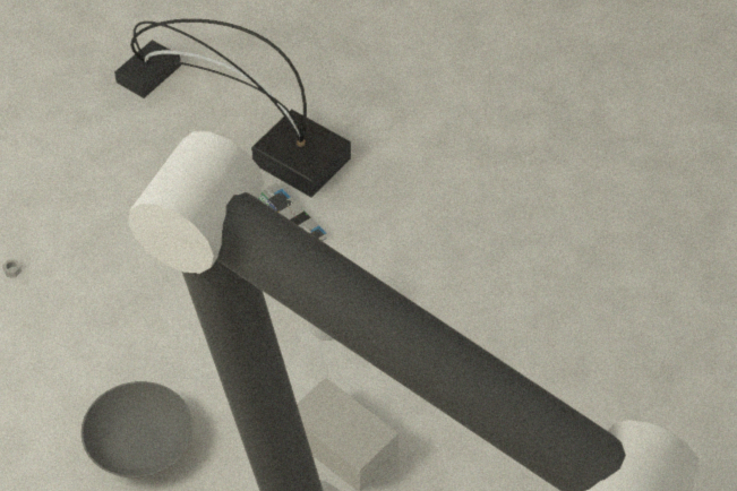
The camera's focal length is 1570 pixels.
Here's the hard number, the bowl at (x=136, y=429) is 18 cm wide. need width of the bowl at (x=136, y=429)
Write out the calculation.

Real span: about 18.0 cm (from the question)
Answer: 18.0 cm
